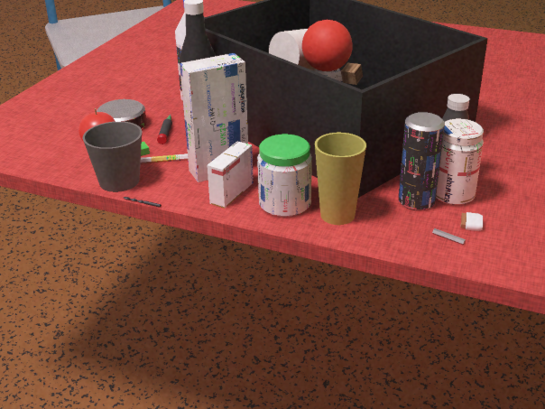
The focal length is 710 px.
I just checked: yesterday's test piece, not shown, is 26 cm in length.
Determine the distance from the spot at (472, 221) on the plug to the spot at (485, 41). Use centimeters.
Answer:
32.4 cm
